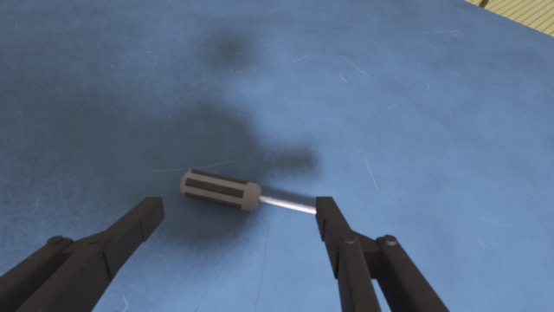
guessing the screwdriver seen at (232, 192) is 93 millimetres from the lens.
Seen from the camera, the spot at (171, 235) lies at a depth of 174 millimetres.
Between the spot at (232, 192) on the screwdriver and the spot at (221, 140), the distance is 67 millimetres.
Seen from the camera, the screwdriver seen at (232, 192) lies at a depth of 172 millimetres.
